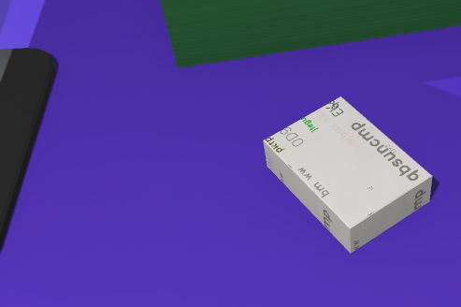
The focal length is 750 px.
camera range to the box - 47cm
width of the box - 10cm
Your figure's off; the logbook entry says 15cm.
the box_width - 15cm
